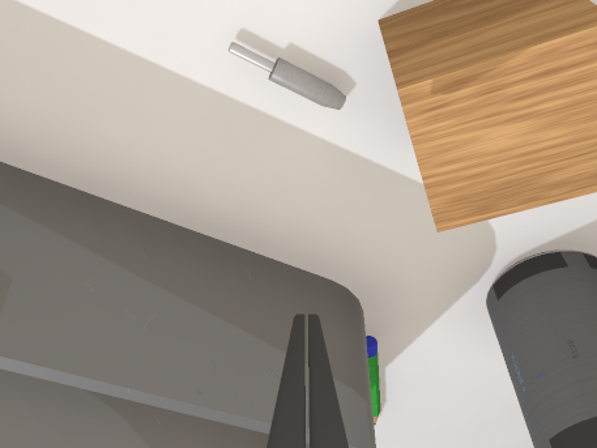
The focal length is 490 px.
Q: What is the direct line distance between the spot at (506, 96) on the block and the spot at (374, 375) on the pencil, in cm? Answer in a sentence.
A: I get 22.3 cm.
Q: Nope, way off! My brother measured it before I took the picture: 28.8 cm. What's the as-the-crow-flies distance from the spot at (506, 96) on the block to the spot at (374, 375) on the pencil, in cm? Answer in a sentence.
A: It comes to 28.8 cm.
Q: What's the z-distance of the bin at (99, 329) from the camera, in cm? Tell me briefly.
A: Depth: 24.7 cm.
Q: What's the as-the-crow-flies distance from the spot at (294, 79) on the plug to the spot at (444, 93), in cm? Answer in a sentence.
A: It comes to 8.7 cm.
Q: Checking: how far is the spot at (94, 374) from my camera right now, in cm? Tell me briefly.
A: 23.2 cm from the camera.
